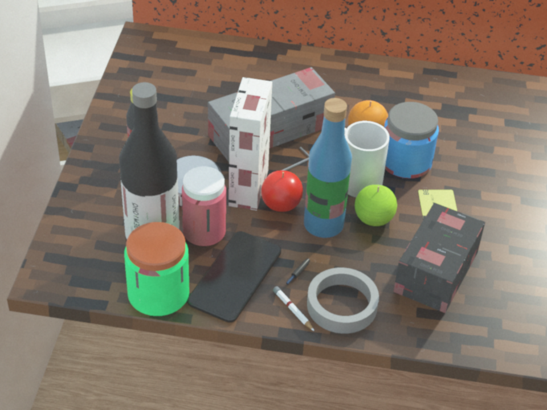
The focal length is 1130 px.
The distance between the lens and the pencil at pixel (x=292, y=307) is 1.6 metres.
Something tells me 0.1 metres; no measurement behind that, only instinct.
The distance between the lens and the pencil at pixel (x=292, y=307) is 1.6 metres.
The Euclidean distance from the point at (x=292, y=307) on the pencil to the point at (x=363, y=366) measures 0.9 metres.
